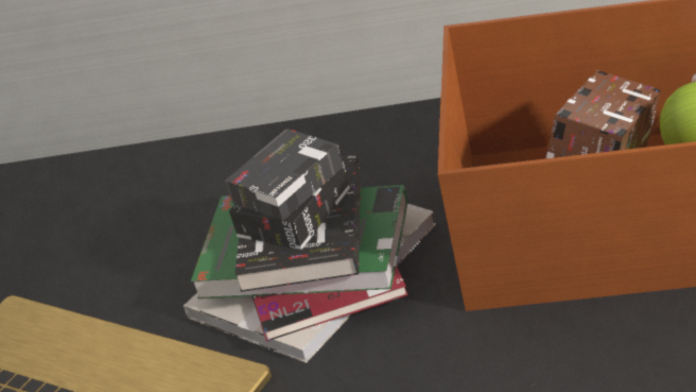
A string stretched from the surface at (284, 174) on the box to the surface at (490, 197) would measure 0.21 m.
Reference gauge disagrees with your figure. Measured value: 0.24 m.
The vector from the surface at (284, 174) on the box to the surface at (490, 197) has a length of 0.24 m.
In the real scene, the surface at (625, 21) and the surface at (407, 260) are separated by 0.38 m, point to point.
